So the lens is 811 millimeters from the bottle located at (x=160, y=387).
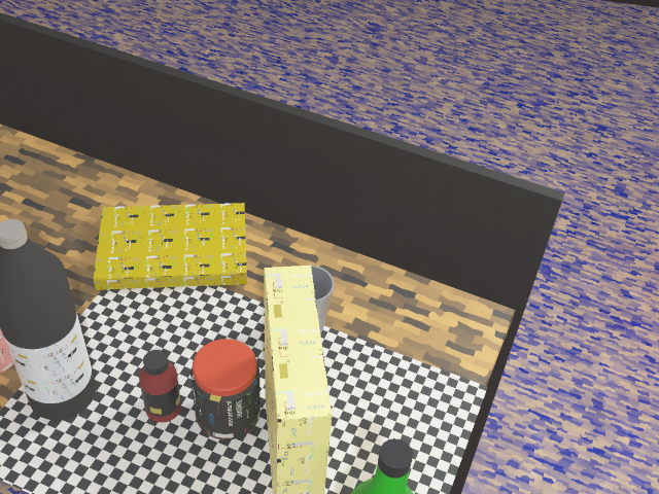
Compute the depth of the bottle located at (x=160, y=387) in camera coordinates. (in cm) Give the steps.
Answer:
Distance = 81.1 cm (from the question)
There's nothing to calculate: the depth is 81.1 cm.
